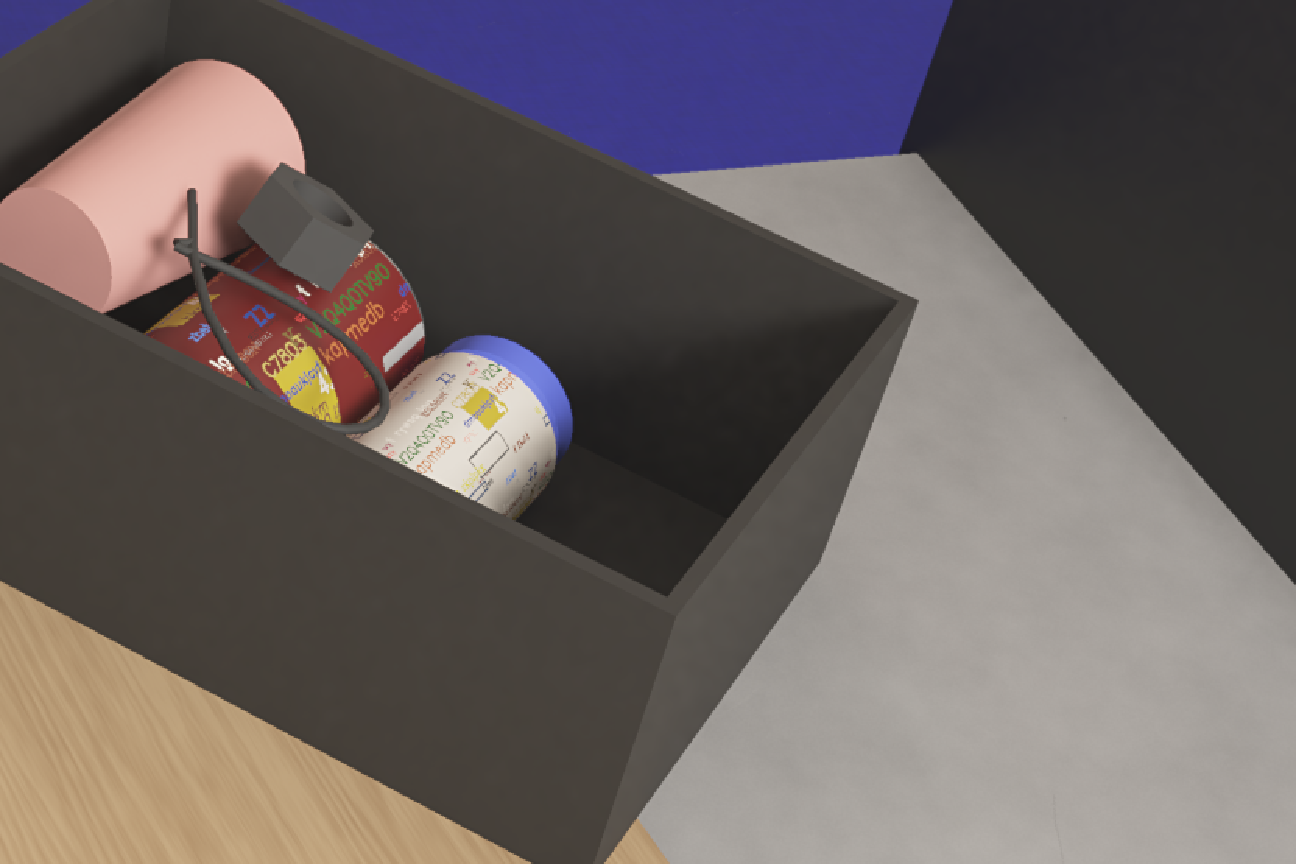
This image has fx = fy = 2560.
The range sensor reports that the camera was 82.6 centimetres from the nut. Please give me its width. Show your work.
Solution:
Distance ≈ 82.6 cm (from the question)
Endpoints: (259, 193), (353, 263)
Size in pixels = sqrt((353 - 259)^2 + (263 - 193)^2) = 117 px
Actual size = distance * size in pixels / focal length = 82.6 * 117 / 2560 = 3.8 cm
